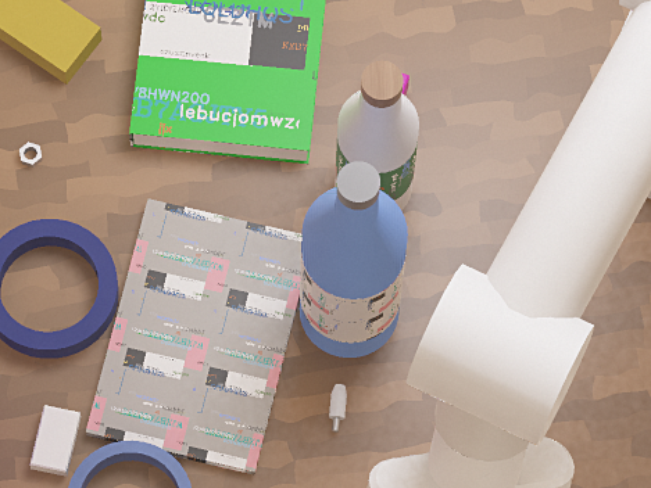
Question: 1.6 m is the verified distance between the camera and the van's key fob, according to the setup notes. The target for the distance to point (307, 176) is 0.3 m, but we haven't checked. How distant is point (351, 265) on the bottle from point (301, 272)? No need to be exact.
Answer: about 0.1 m

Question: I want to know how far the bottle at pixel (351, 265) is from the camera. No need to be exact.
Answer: about 2.7 m

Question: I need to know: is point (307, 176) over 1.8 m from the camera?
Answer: yes

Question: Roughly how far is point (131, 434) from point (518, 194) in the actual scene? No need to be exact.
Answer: about 0.4 m

